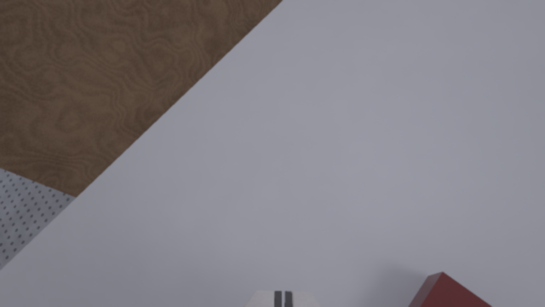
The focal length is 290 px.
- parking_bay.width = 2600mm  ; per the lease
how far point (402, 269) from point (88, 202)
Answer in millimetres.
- 206mm
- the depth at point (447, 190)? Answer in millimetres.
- 160mm
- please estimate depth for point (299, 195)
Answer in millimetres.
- 177mm
